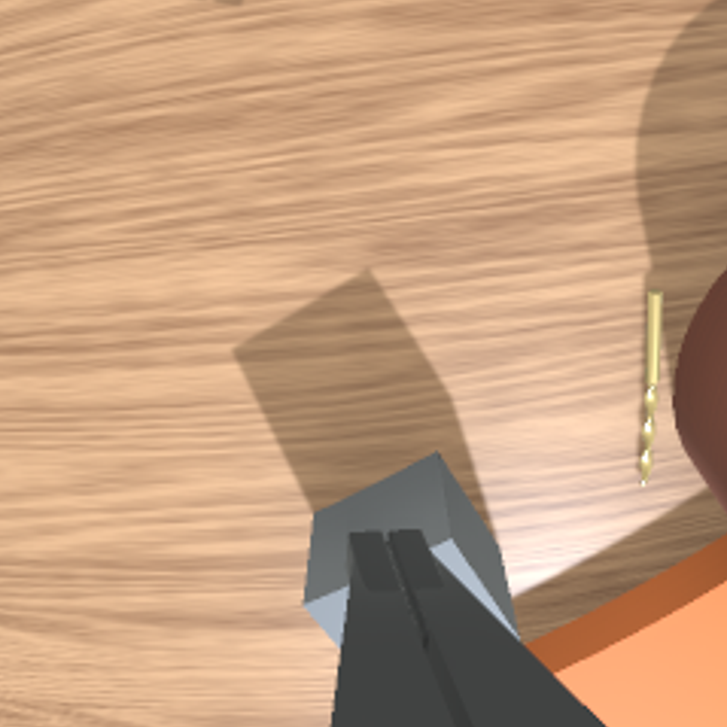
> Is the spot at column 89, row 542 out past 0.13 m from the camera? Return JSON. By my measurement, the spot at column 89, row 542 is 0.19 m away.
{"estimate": true}
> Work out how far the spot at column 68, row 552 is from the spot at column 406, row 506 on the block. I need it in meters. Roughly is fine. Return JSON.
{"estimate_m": 0.09}
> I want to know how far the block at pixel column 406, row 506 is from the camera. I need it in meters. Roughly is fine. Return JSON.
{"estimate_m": 0.17}
